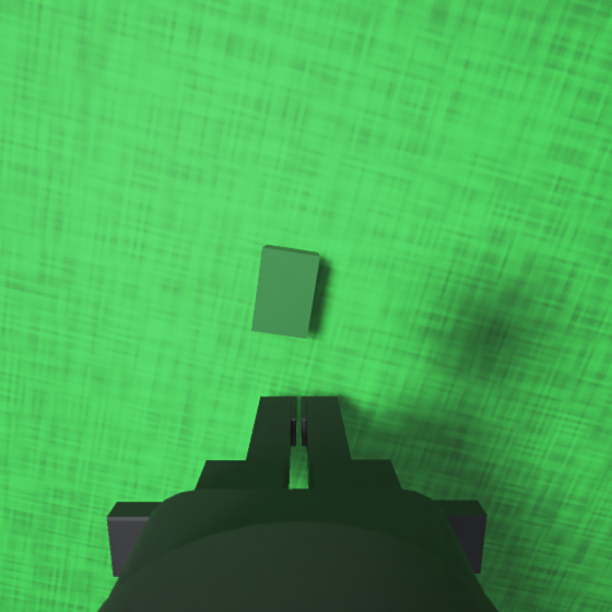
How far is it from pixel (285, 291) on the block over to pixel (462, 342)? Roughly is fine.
8 centimetres.
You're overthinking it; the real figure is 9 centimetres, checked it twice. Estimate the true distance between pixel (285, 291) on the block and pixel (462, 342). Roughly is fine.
9 centimetres.
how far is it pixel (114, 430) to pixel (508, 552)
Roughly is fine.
22 centimetres.
